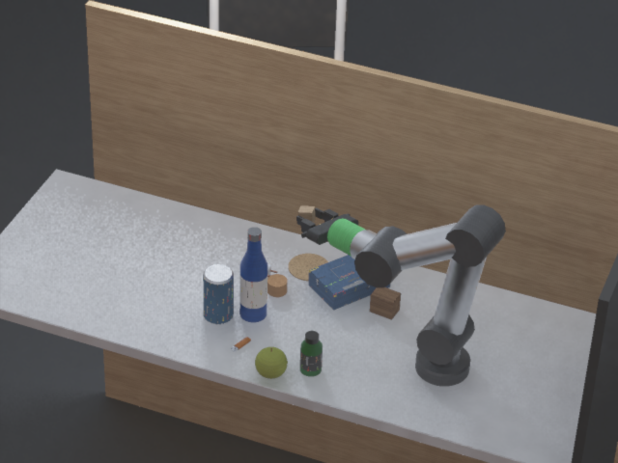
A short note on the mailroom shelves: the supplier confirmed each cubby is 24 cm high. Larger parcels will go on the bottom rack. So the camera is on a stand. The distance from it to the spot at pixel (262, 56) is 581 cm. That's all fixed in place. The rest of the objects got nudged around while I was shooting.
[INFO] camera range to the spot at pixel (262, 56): 581 cm
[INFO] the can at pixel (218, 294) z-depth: 537 cm
